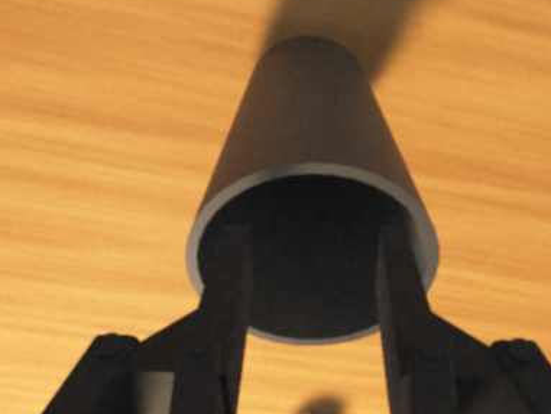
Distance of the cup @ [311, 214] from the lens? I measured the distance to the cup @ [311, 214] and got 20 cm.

20 cm

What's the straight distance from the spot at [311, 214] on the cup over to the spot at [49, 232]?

13.6 cm

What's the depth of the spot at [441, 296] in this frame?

29.1 cm

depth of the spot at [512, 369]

9.4 cm

